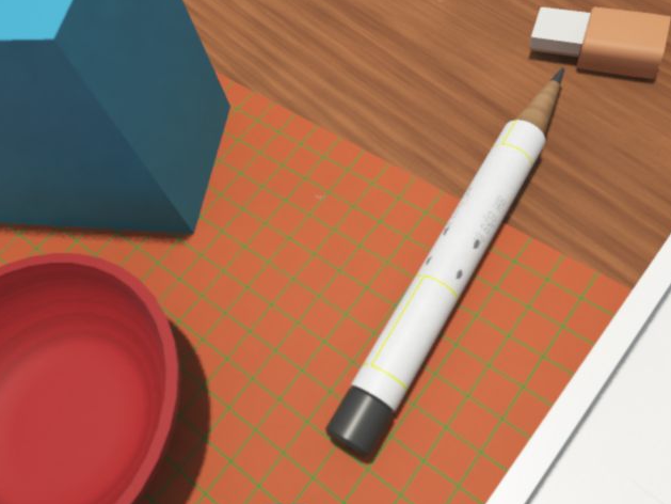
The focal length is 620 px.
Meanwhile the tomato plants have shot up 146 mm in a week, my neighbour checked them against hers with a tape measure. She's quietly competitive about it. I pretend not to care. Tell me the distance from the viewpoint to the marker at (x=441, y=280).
167 mm
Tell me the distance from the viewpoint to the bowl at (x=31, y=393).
180 mm
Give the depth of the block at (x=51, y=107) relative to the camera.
151 mm
